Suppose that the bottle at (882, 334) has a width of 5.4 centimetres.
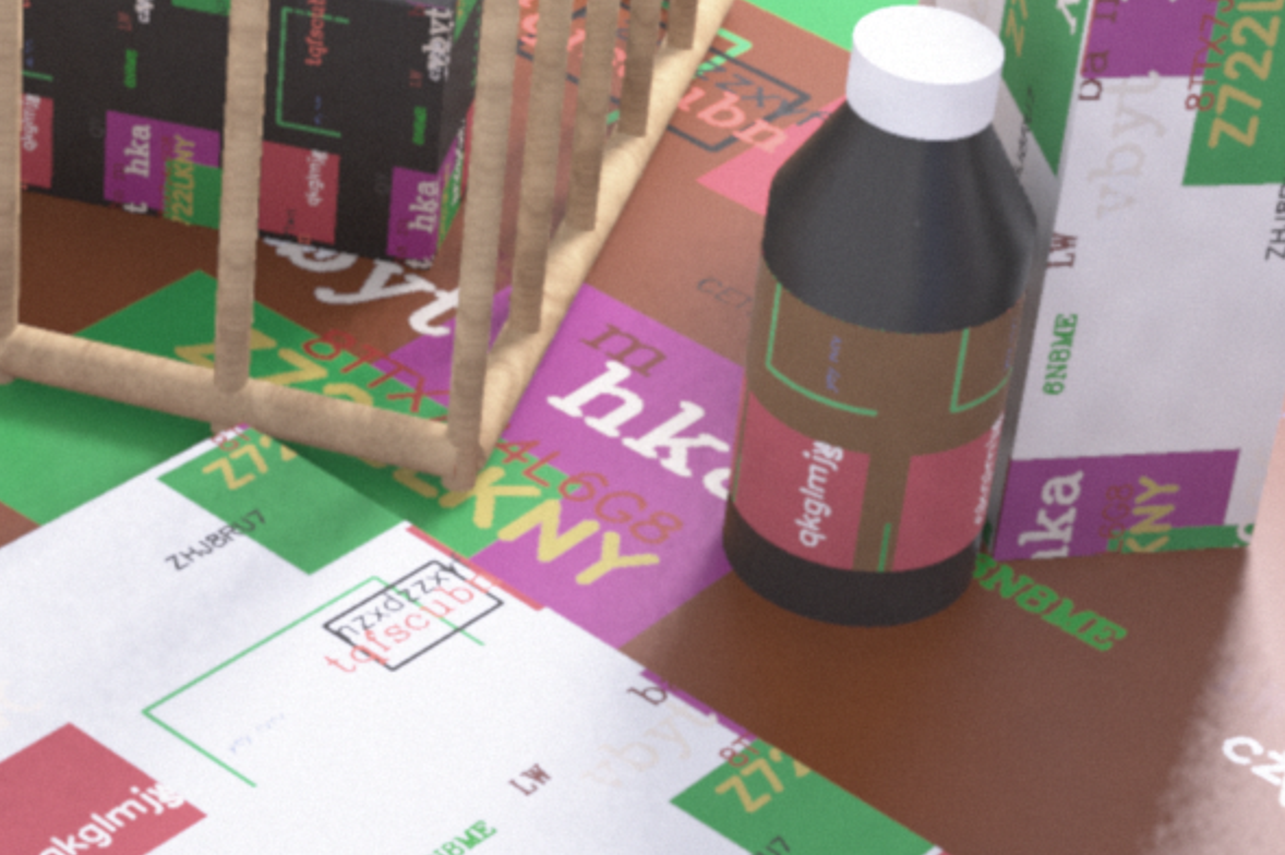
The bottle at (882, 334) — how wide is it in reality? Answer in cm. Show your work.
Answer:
Real size ≈ 5.4 cm (your figure)
No estimate is needed, so the answer is 5.4 cm.
